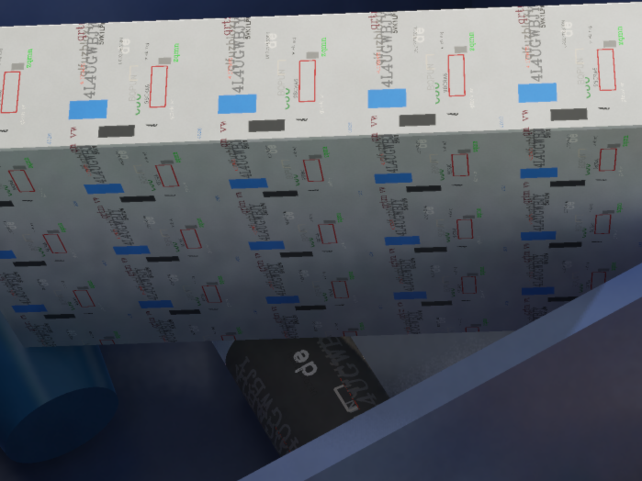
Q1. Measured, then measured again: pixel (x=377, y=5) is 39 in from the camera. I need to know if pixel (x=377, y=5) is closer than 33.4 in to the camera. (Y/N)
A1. N

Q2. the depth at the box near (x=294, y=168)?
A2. 28.1 in

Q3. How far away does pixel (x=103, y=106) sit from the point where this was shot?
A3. 27.9 in

